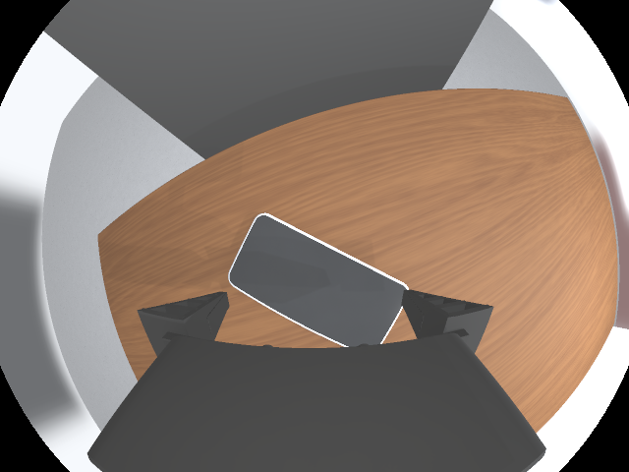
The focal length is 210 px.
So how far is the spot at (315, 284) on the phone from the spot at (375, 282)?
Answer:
4.6 centimeters
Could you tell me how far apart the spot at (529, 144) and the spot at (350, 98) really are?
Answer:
63.1 centimeters
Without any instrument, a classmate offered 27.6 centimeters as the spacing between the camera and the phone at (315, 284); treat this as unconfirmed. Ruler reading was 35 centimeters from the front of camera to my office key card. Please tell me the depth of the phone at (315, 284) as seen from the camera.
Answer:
15.9 centimeters
